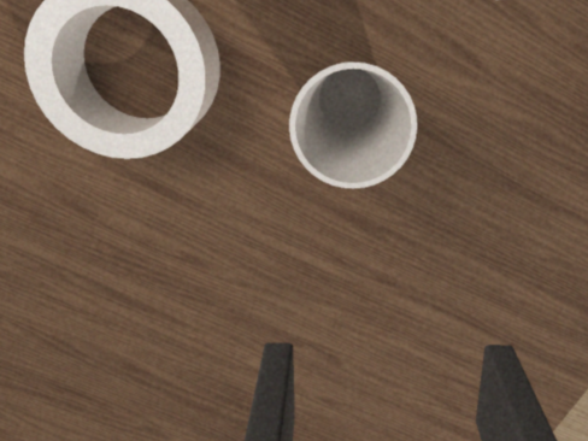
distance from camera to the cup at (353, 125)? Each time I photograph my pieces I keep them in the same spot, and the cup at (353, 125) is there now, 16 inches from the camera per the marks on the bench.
16 inches.
